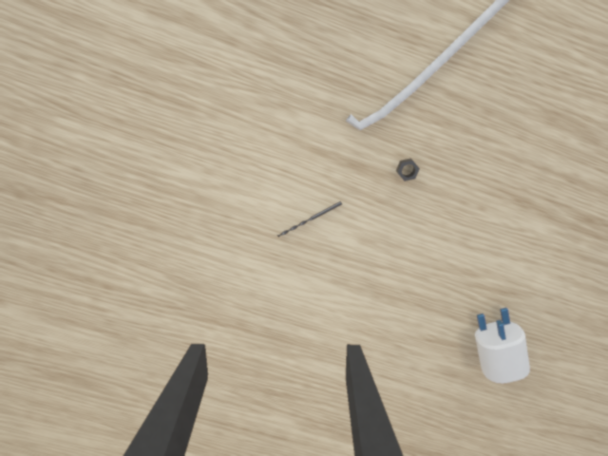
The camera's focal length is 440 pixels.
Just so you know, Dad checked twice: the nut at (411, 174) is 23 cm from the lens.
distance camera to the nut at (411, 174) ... 23 cm
